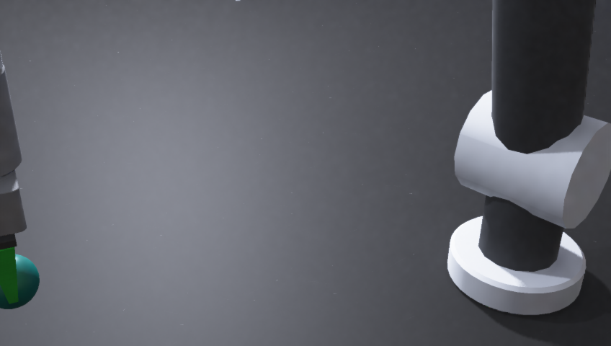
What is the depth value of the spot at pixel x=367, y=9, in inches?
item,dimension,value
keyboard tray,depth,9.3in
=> 62.9
